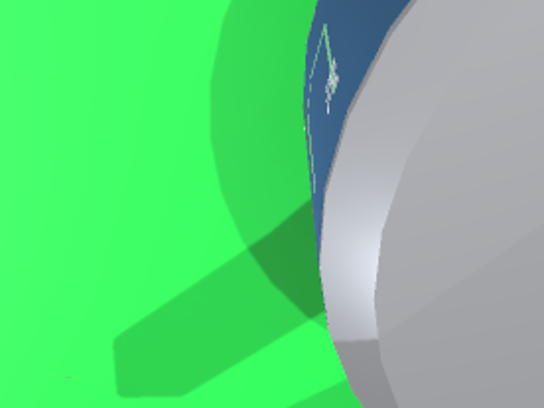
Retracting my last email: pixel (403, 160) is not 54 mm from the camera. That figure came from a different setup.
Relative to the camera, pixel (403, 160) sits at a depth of 68 mm.
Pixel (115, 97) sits 105 mm from the camera.
